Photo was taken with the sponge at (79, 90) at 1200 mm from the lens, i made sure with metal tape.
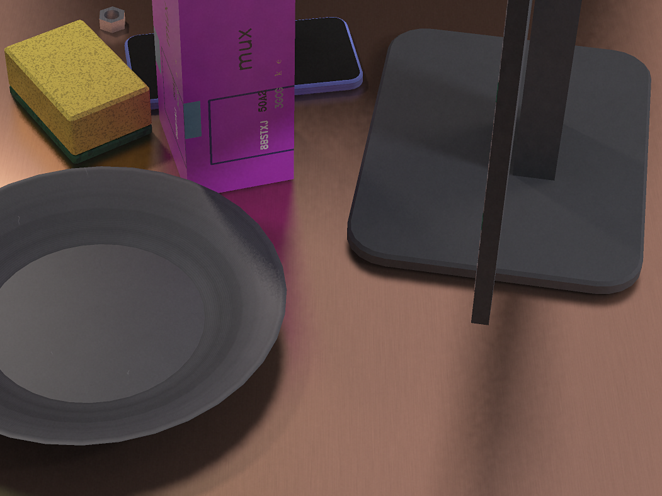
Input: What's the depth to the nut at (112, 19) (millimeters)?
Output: 1317 mm
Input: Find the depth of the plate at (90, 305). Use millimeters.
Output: 1101 mm
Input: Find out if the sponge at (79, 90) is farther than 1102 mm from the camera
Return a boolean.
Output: true
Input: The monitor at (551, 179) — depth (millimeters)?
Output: 1189 mm
